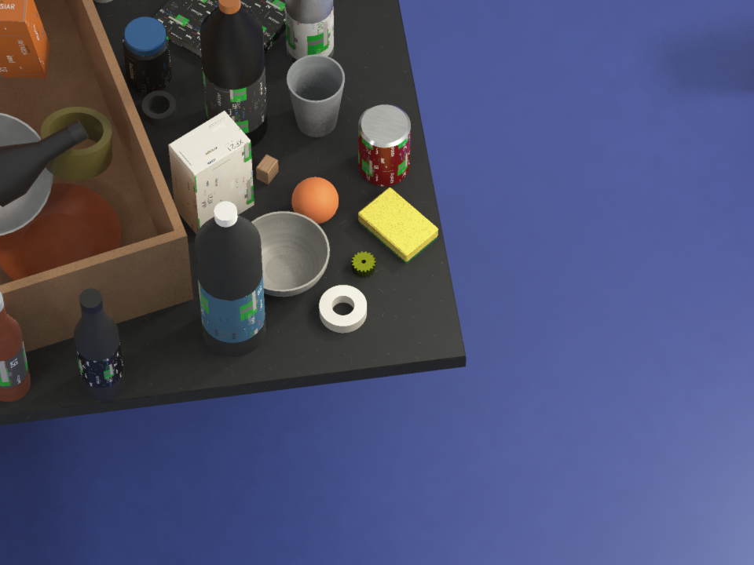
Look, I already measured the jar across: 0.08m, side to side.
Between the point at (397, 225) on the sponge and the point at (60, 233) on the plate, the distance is 0.59m.
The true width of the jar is 0.08m.
